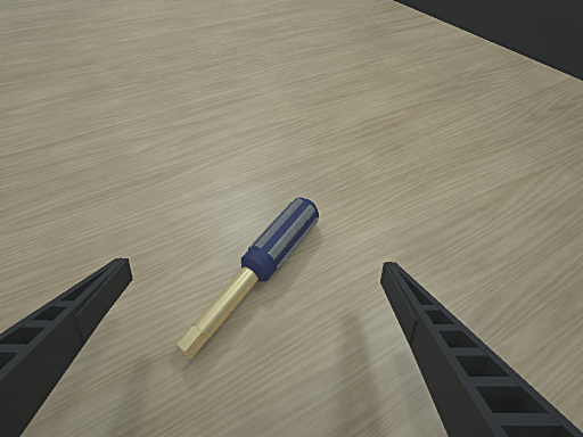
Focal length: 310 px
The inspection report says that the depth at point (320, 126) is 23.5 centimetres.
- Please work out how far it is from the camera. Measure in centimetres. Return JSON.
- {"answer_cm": 23.5}
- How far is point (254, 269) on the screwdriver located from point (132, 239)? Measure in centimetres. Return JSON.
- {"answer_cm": 7.6}
